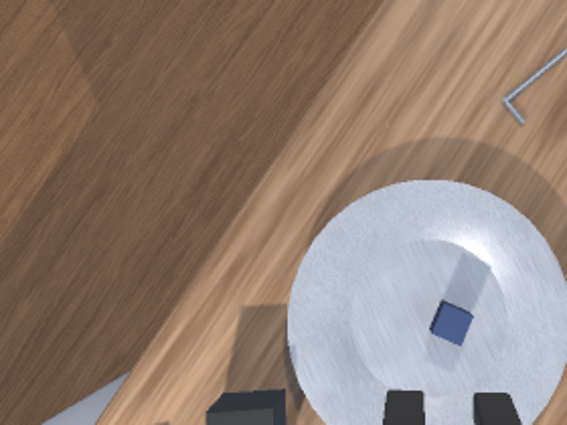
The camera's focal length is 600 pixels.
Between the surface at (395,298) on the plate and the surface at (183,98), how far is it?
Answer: 90.4 cm.
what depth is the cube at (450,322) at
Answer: 39.3 cm.
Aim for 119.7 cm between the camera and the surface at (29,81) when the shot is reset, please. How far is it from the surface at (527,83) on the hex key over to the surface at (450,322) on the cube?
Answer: 17.9 cm.
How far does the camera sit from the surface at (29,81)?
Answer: 128.5 cm.
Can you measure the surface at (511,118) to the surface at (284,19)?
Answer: 86.9 cm.
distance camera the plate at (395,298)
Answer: 42 cm.
